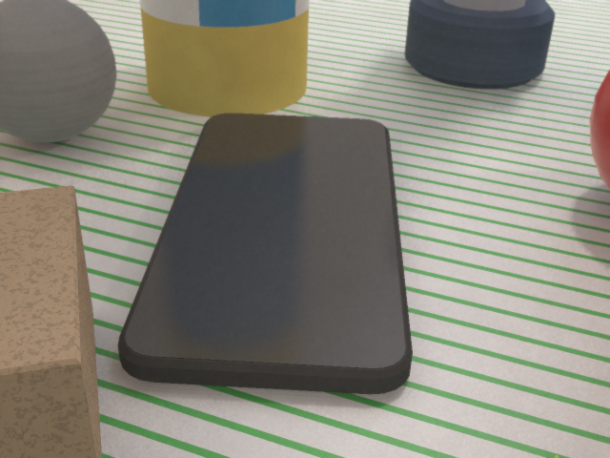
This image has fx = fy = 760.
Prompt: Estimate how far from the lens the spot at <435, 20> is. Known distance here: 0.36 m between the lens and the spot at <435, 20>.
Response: 0.36 m

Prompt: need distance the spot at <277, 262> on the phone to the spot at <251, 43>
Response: 0.129 m

